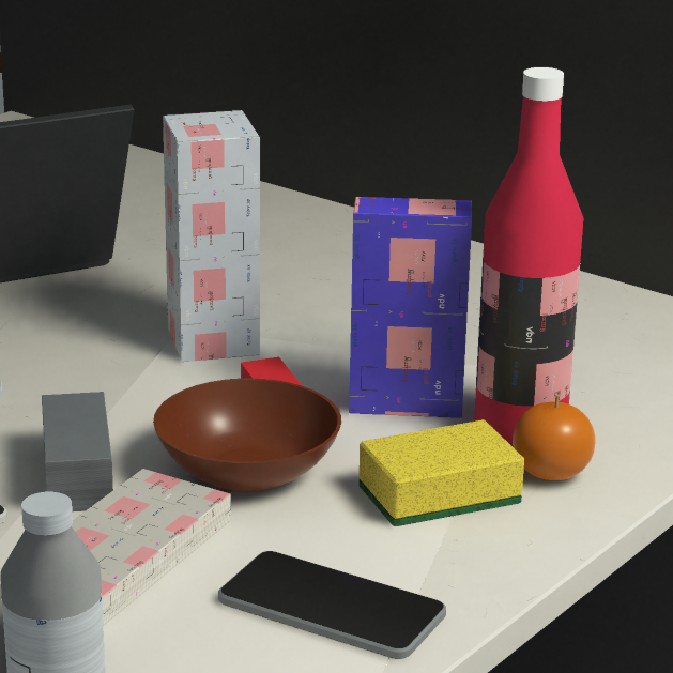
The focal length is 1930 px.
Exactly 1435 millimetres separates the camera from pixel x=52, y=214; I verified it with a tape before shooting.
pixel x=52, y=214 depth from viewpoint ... 1435 millimetres
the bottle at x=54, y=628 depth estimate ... 909 millimetres
